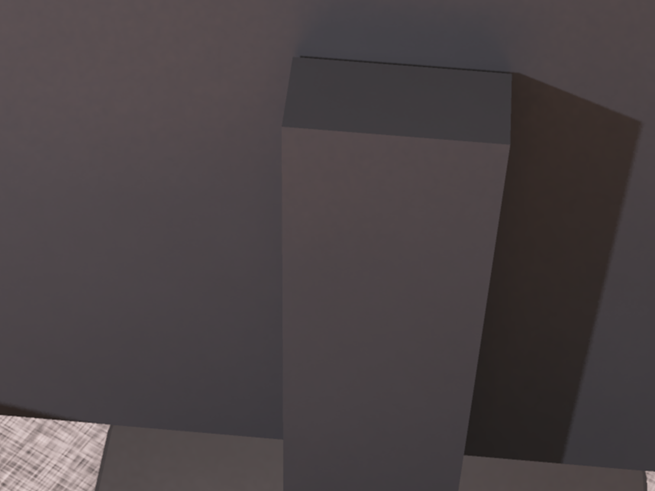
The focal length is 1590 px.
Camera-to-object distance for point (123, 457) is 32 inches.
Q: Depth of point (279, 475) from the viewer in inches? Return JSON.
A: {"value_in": 31.8}
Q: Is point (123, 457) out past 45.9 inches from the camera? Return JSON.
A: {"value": false}
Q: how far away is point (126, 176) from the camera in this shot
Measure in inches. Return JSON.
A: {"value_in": 22}
